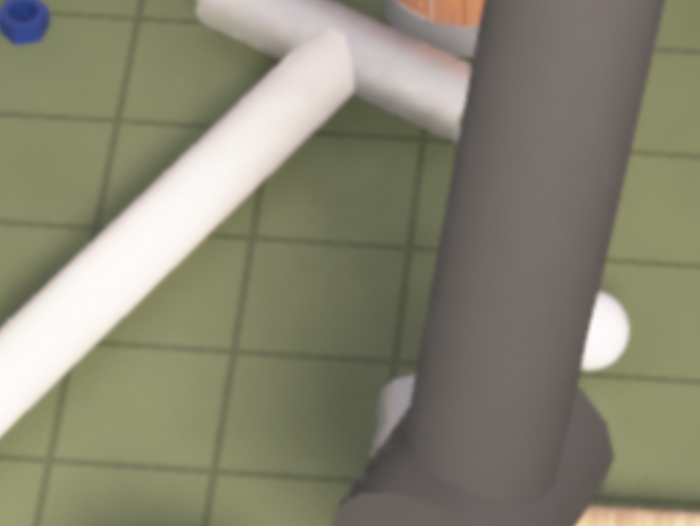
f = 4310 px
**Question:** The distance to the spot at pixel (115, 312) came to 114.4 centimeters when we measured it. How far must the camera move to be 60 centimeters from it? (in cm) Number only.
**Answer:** 54.4

